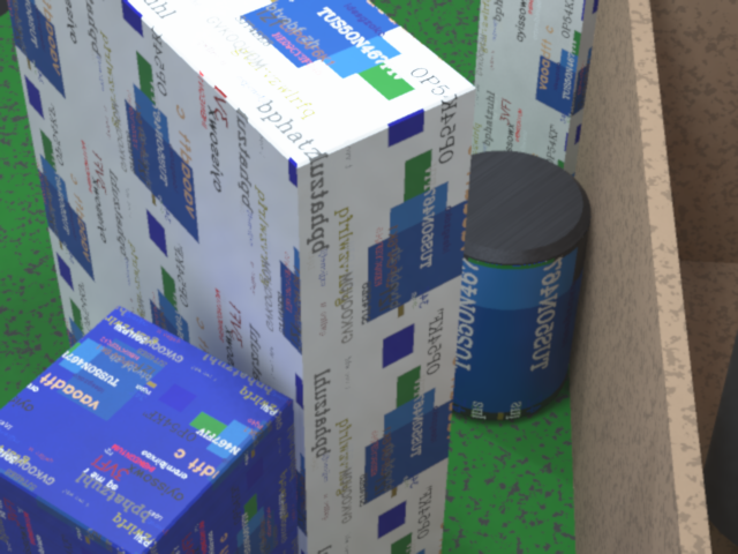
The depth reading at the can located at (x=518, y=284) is 65.9 cm.
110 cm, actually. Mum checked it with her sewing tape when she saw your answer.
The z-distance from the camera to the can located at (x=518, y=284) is 110 cm.
